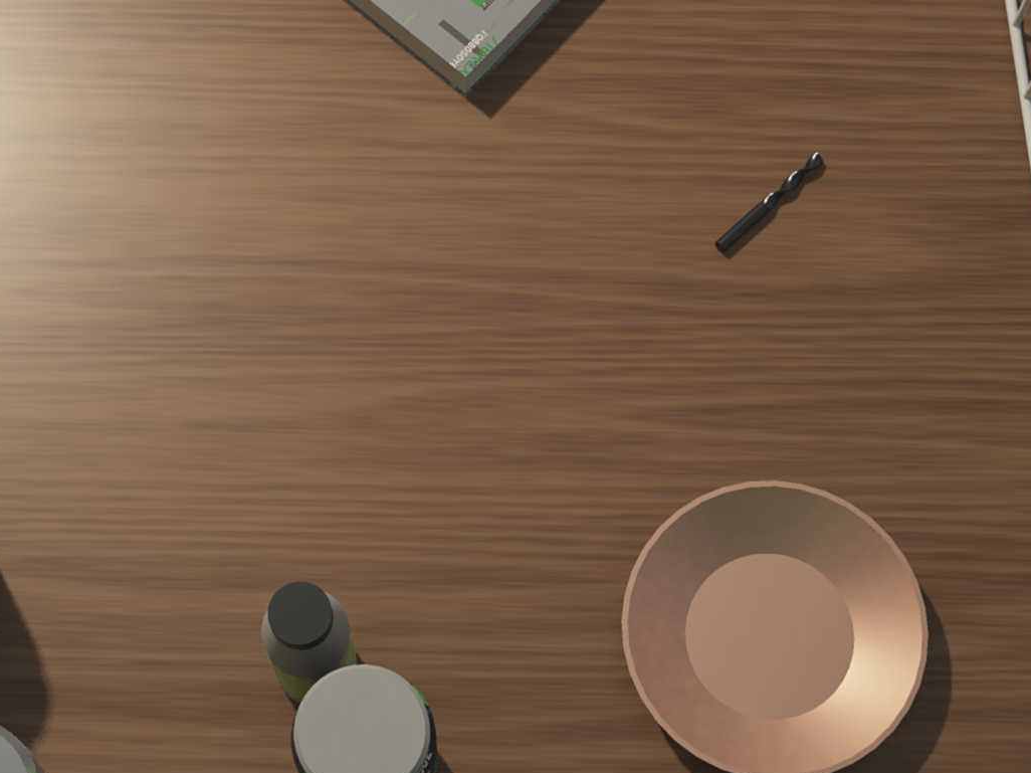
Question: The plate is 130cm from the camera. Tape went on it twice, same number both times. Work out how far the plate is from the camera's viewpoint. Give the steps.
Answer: Distance from the camera = 130.0 cm (from the question)
There's nothing to calculate: the depth is 130.0 cm.
